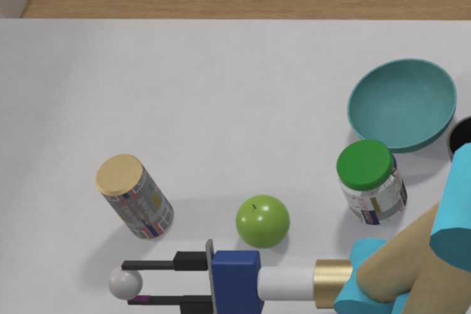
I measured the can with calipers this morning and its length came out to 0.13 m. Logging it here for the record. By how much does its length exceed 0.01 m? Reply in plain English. Going by the figure you gave, it's 0.12 m.
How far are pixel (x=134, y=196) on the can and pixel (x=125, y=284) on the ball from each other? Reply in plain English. It comes to 0.14 m.
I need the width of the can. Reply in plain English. 0.06 m
